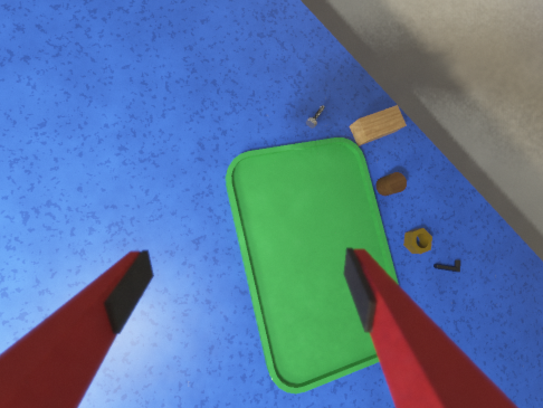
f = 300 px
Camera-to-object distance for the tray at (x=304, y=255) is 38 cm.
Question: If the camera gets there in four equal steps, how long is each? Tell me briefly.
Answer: That would be 9.5 cm.

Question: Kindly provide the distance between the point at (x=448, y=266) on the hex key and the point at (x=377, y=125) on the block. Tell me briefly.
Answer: I get 22.7 cm.

